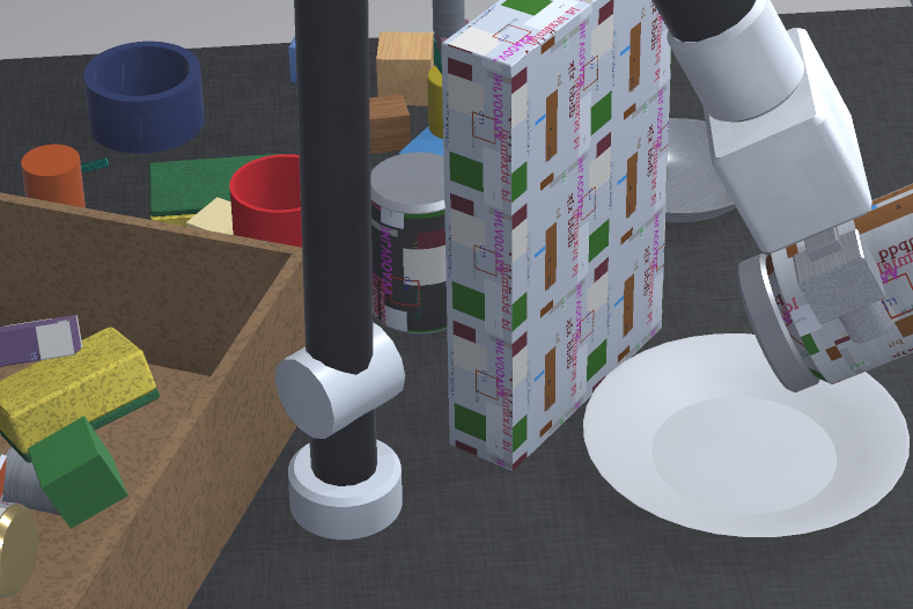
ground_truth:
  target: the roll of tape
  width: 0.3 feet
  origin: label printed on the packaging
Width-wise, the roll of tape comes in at 0.3 feet.
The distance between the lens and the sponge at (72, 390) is 5.6 feet.
